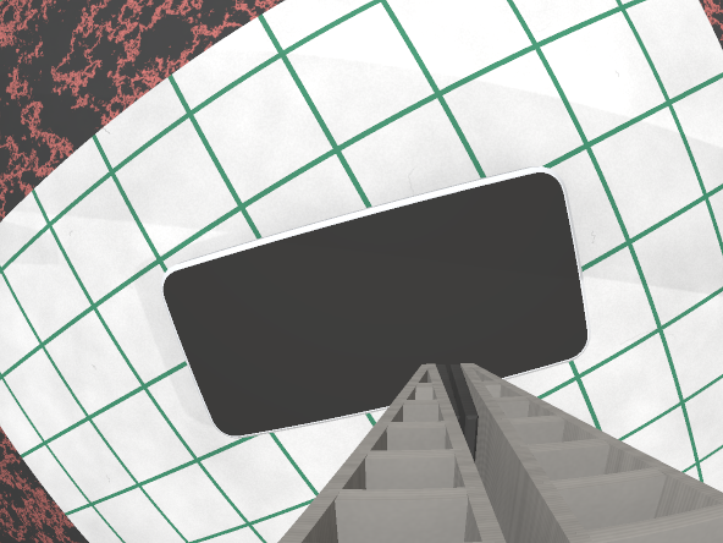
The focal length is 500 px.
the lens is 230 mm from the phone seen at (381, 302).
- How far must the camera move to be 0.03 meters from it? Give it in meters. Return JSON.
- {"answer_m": 0.2}
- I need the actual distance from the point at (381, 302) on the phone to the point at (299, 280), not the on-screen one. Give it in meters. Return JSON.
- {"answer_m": 0.039}
